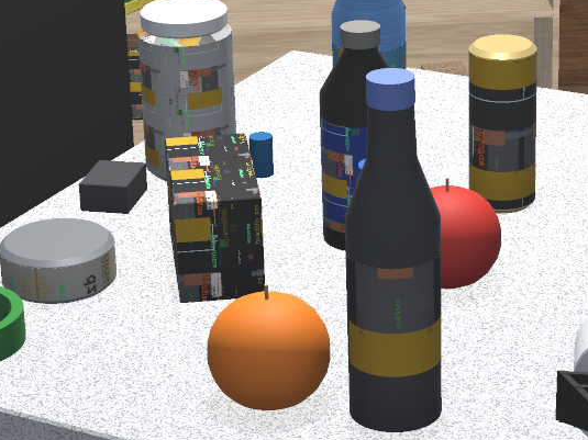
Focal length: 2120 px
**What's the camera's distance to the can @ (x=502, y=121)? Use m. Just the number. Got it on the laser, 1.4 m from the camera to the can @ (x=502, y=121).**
1.4

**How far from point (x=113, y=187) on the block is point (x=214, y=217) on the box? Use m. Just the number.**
0.17

